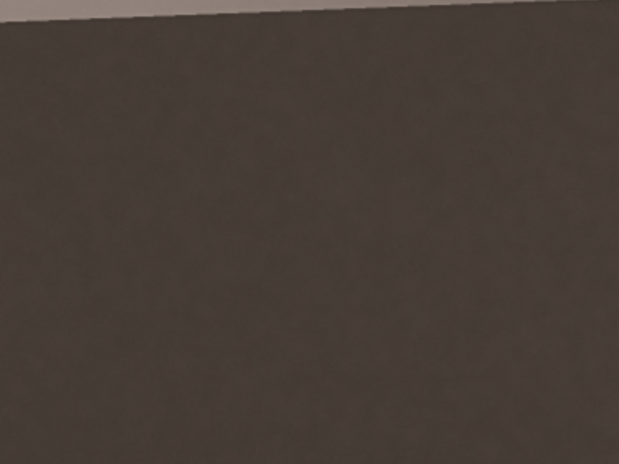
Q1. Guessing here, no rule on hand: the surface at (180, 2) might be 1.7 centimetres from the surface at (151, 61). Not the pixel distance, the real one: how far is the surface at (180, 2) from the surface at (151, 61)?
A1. Taking depth into account, the surface at (180, 2) and the surface at (151, 61) are 1.5 centimetres apart.

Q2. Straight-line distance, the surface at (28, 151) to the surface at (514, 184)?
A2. Measured in 3D, the distance from the surface at (28, 151) to the surface at (514, 184) is 11 centimetres.

